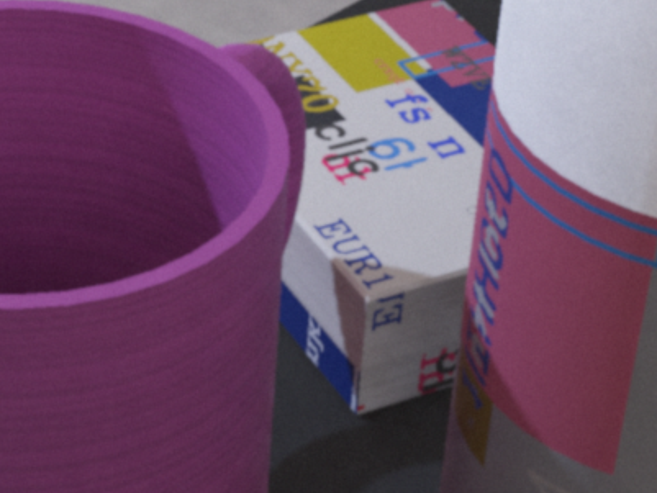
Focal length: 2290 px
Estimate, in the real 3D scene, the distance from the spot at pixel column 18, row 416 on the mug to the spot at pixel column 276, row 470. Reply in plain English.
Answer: A straight line from the spot at pixel column 18, row 416 on the mug to the spot at pixel column 276, row 470 would be 10.9 centimetres long.
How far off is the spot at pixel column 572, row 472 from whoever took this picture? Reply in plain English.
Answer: The spot at pixel column 572, row 472 is at a depth of 33.6 centimetres.
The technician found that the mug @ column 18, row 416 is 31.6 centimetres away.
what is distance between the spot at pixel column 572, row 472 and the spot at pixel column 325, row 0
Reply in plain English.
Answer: The straight-line distance between the spot at pixel column 572, row 472 and the spot at pixel column 325, row 0 is 148.2 centimetres.
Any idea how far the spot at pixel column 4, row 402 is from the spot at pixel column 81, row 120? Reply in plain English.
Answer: In the real scene, the spot at pixel column 4, row 402 and the spot at pixel column 81, row 120 are separated by 7.8 centimetres, point to point.
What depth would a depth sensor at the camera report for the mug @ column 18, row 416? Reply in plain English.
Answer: Along the camera's viewing axis, the mug @ column 18, row 416 is 31.6 centimetres out.
